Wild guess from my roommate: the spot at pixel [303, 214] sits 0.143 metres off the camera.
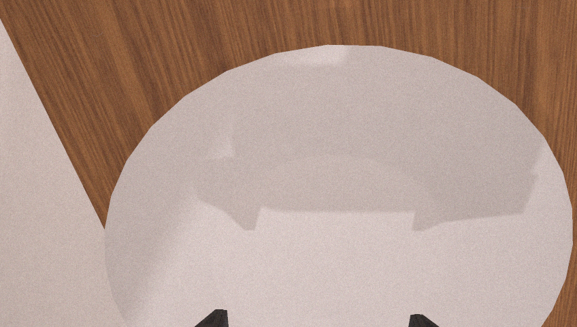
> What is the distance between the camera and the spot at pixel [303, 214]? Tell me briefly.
Around 0.163 metres.
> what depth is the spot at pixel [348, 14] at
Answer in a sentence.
The camera is 0.132 metres from the spot at pixel [348, 14].
